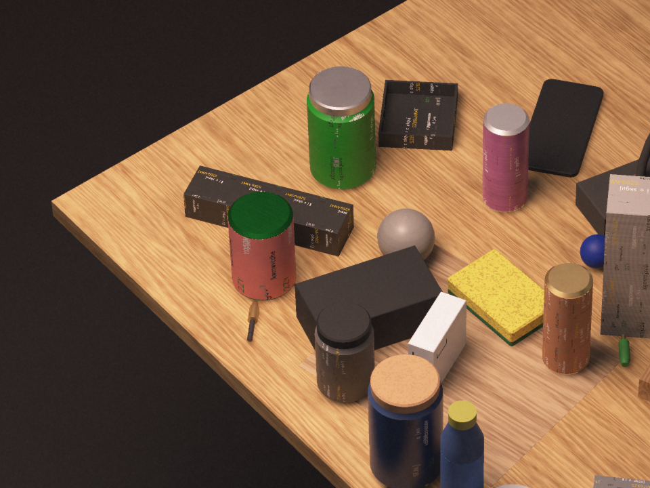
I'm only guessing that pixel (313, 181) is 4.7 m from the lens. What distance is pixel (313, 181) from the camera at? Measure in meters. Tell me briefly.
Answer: 3.82 m, roughly.
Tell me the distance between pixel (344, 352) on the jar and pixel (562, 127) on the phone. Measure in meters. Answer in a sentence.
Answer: I get 0.5 m.
